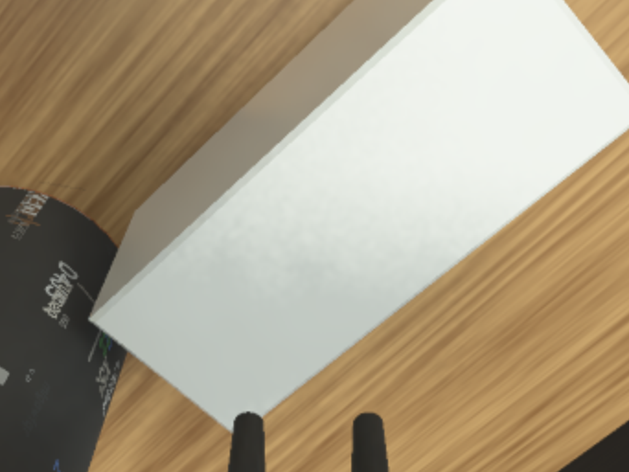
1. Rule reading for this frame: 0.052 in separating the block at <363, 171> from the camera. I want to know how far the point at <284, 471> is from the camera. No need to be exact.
10 in
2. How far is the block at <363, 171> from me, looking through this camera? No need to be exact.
Roughly 6 in. The 0.052 in figure must have the wrong number or unit.
